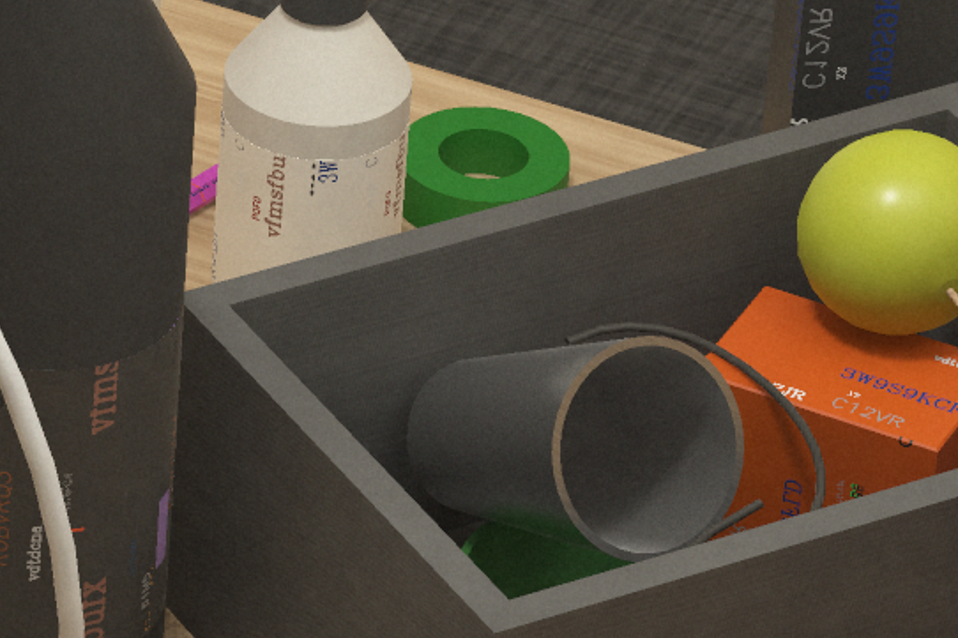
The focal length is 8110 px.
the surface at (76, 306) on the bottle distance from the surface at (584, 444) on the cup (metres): 0.23
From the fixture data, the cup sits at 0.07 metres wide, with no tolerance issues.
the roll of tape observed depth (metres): 3.08
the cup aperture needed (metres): 0.07
